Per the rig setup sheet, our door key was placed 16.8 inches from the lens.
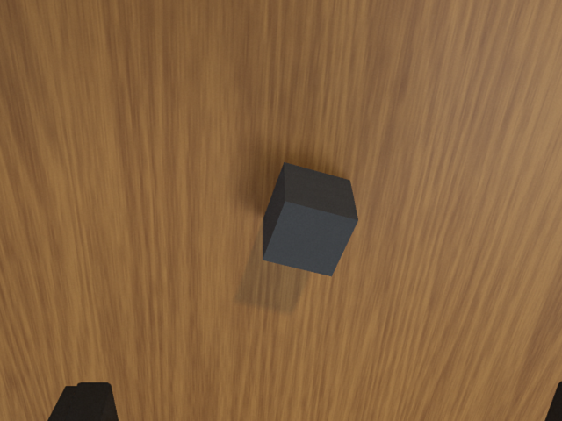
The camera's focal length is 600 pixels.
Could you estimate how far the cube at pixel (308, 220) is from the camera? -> approximately 6.8 inches
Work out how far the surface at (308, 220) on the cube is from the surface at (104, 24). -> approximately 3 inches
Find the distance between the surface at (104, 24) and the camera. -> approximately 6.4 inches
